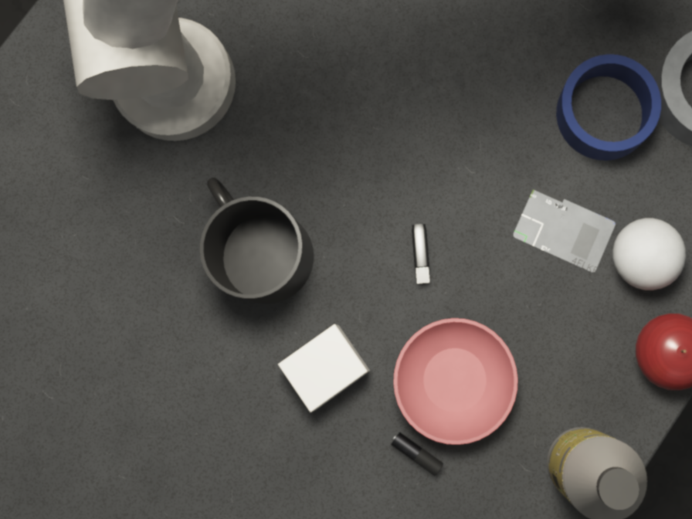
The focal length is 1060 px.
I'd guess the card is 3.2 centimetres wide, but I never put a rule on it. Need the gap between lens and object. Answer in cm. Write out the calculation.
Real size ≈ 5.3 cm
Edges: (553, 254), (575, 204)
Size in the image = √((575 - 553)² + (254 - 204)²) = 55 px
Depth = focal length · real size / size in the image = 1060 · 5.3 / 55 = 102.1 cm
